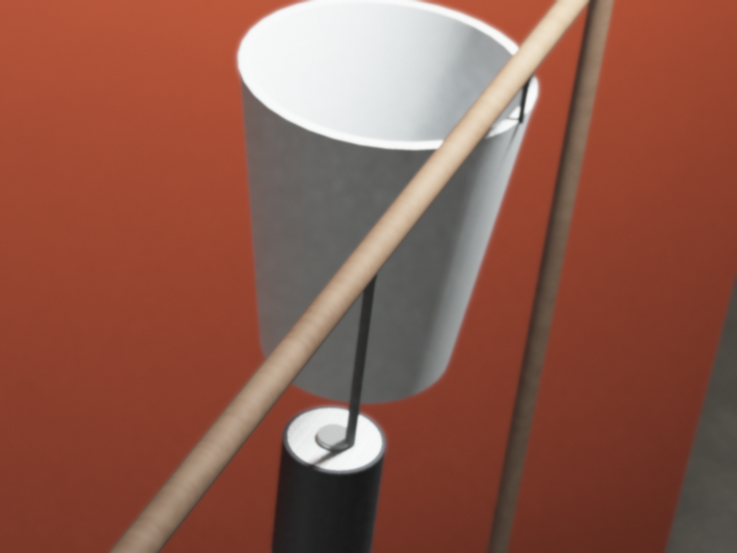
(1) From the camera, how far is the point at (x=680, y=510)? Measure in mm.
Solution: About 2089 millimetres.
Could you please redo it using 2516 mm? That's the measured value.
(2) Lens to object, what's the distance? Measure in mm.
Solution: 2516 millimetres.
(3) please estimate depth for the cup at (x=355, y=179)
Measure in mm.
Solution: About 675 millimetres.
